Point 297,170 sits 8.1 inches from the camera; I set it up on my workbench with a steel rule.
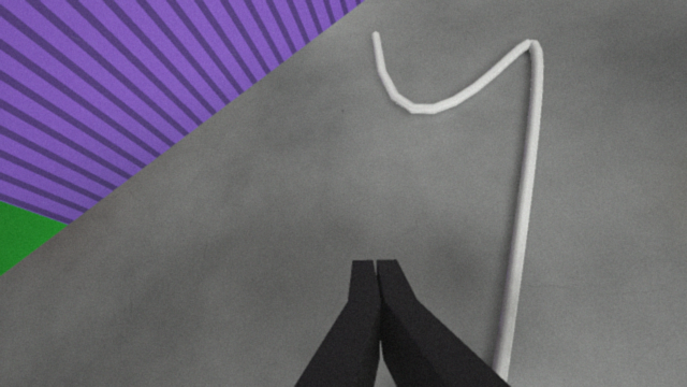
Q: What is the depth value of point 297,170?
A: 8.1 inches
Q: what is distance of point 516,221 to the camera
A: 6 inches
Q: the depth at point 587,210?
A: 5.9 inches
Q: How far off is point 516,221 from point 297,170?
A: 5 inches
